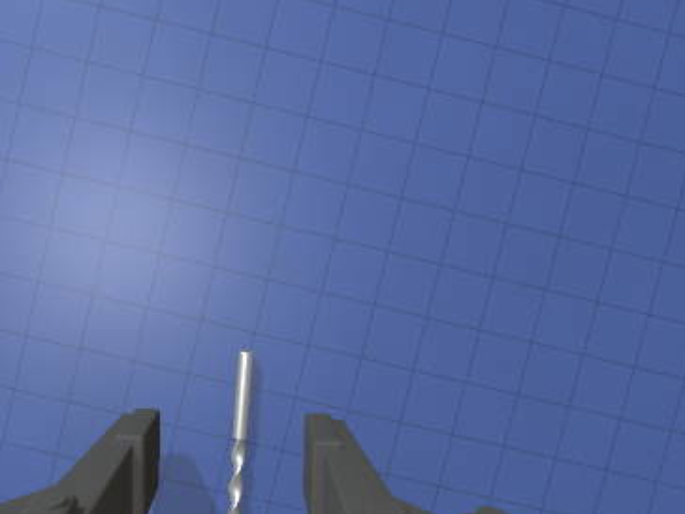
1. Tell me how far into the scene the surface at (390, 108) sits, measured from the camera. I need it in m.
0.126
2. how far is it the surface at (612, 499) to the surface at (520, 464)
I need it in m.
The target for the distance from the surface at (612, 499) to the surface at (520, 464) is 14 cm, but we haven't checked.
0.027
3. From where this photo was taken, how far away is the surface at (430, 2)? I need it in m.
0.127
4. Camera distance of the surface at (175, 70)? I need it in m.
0.113
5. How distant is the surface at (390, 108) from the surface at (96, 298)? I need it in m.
0.089
